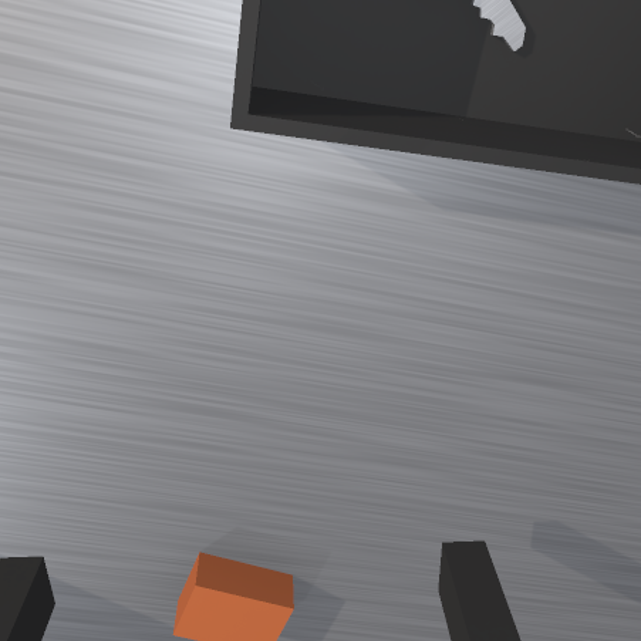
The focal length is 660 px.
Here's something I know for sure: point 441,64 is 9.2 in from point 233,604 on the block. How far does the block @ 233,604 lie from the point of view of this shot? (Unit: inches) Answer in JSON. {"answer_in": 11.5}
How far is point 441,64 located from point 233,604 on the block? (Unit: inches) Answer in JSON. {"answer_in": 9.2}
